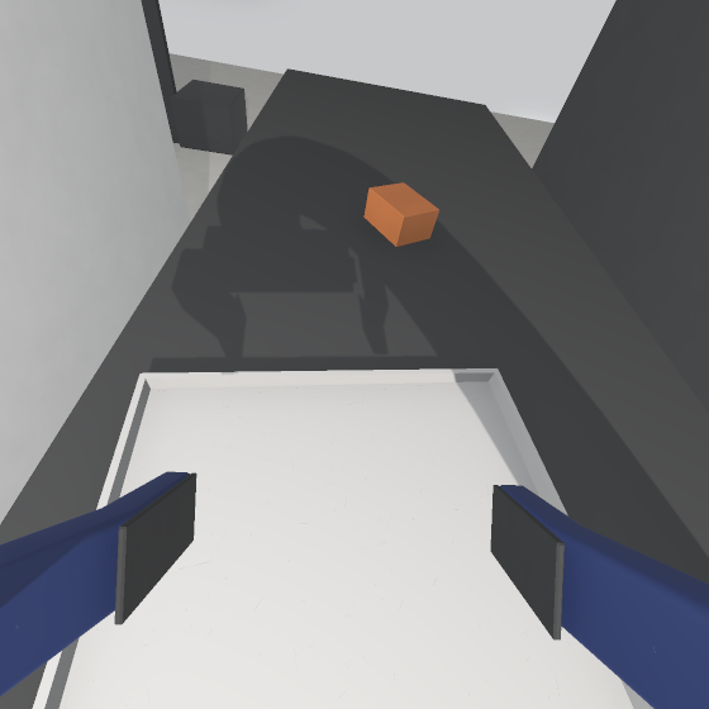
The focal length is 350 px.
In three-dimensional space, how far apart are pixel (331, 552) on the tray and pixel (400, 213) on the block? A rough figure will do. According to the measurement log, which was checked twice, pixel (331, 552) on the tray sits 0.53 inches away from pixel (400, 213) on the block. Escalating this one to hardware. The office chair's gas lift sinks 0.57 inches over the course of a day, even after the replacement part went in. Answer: 0.53 inches can't be right. It looks like about 13 inches.
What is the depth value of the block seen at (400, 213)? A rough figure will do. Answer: 15 inches
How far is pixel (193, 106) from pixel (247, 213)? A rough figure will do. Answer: 88 inches
